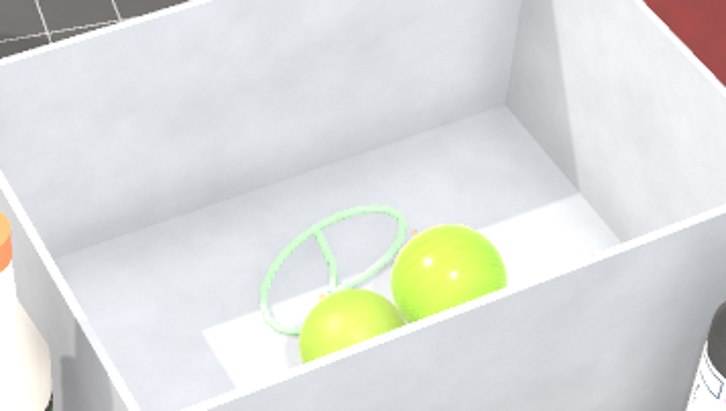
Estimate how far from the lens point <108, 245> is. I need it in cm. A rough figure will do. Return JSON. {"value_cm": 125}
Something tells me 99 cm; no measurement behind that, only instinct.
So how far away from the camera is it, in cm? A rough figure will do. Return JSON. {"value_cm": 125}
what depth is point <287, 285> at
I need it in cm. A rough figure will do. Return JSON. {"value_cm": 124}
